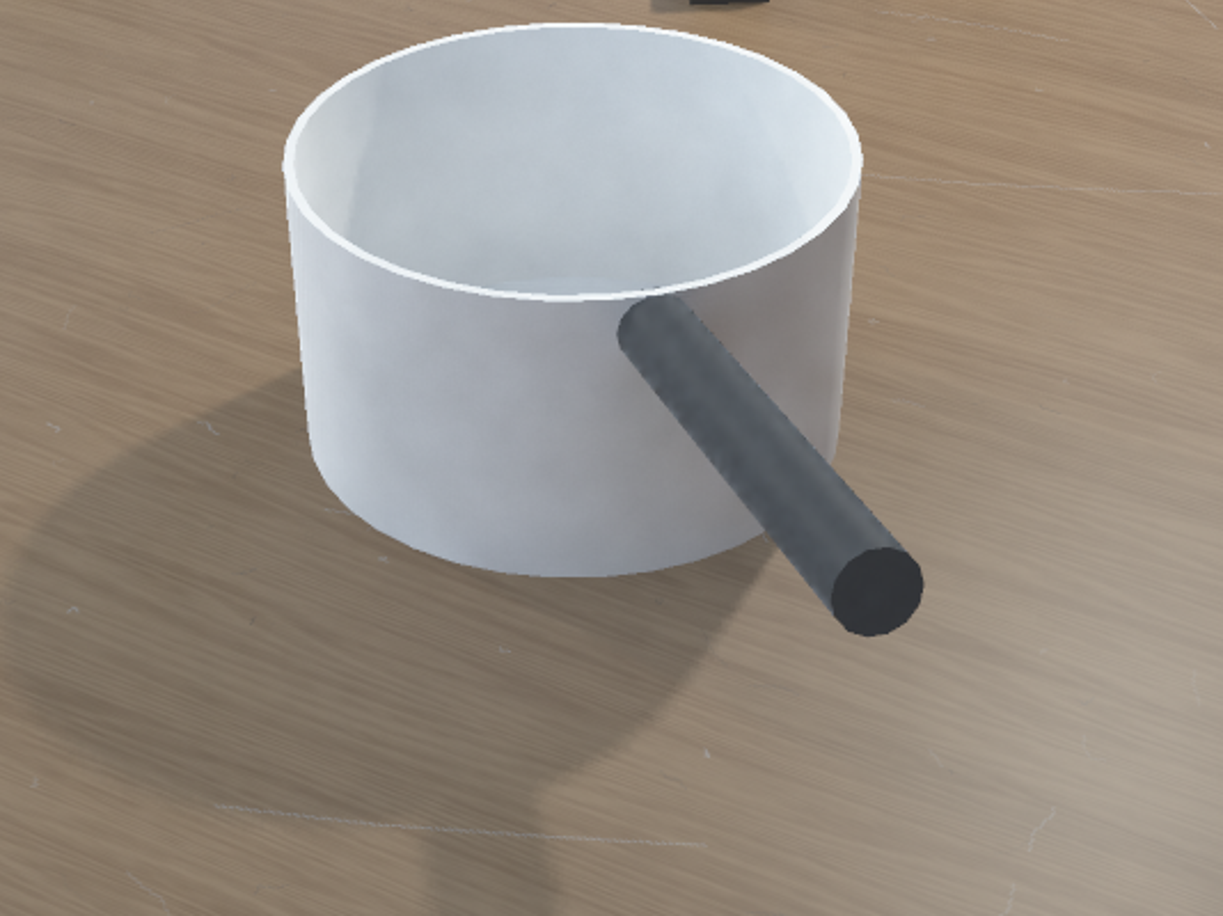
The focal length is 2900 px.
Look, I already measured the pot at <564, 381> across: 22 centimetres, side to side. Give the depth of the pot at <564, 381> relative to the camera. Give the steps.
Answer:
True size ≈ 22.0 cm (given)
Opposite edges: (302, 368), (849, 315)
Size in pixels = sqrt((849 - 302)^2 + (368 - 315)^2) = 550 px
Depth = focal length * true size / size in pixels = 2900 * 22.0 / 550 = 116.0 cm
